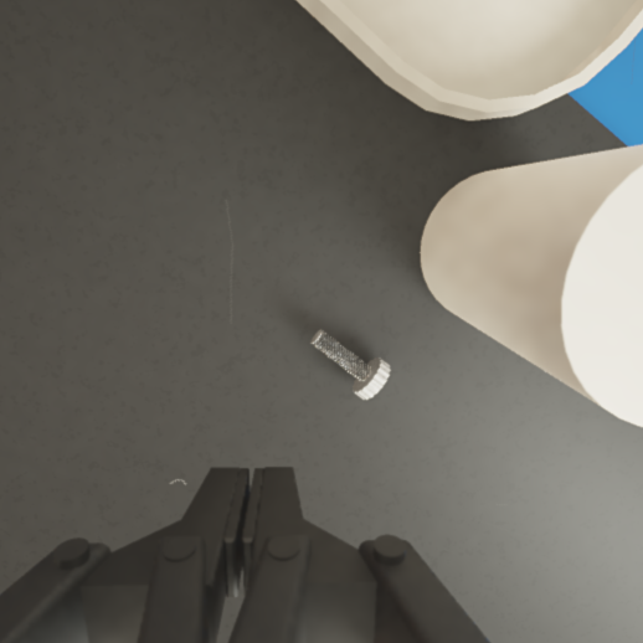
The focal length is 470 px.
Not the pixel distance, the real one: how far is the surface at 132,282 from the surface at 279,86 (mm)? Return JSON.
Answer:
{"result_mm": 75}
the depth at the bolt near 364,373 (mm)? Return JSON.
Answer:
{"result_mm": 153}
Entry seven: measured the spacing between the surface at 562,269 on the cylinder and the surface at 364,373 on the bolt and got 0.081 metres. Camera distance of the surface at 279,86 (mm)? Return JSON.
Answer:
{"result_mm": 135}
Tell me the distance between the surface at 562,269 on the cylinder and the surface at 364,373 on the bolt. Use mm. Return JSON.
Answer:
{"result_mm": 81}
